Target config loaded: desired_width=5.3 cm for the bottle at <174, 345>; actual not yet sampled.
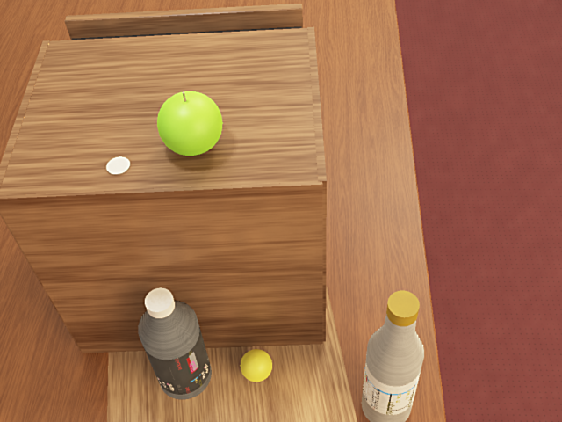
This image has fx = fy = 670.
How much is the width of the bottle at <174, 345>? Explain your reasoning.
Distance from the camera ≈ 75.7 cm
Edge pixels: (146, 352), (201, 334)
Size in the image = √((201 − 146)² + (352 − 334)²) = 58 px
Actual size = distance from the camera × size in the image / focal length = 75.7 × 58 / 670 = 6.6 cm
